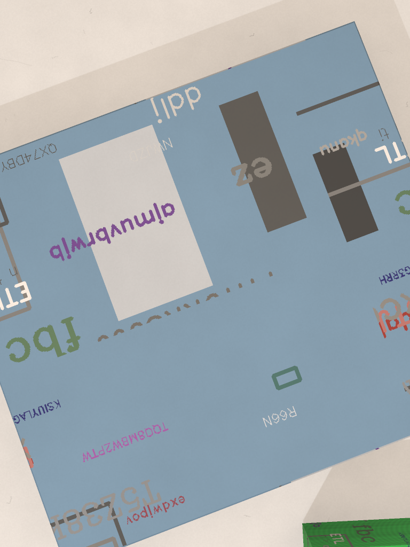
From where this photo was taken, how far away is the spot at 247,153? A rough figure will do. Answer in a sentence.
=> It's 23 centimetres away.
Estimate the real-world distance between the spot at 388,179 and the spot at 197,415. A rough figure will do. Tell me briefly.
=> Straight line: 13 centimetres.
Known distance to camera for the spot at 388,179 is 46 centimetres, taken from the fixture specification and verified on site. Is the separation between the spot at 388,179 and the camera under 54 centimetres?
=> Yes
